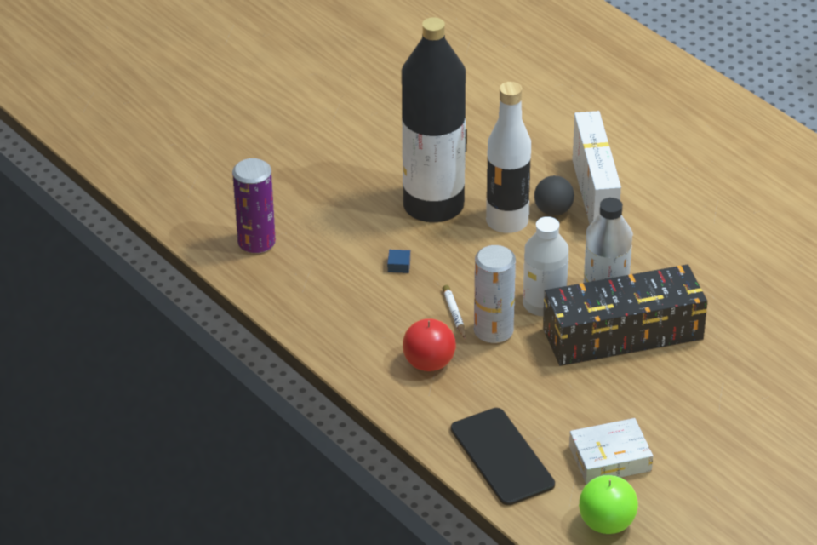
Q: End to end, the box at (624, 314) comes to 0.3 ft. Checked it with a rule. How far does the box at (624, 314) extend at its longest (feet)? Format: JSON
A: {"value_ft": 0.3}
